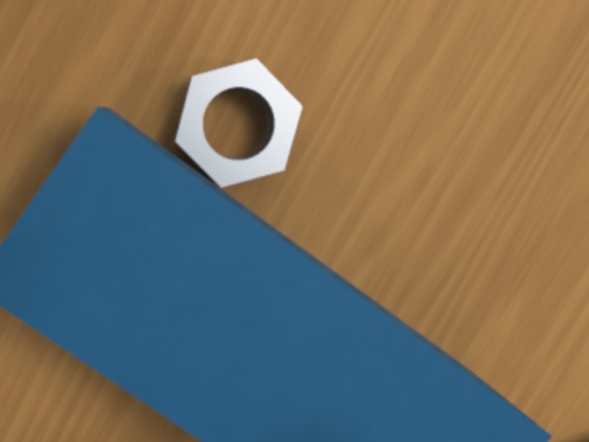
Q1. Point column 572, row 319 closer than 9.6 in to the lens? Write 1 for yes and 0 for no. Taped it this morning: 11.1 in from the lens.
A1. 0

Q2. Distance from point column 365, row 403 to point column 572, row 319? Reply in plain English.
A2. It comes to 3.9 in.

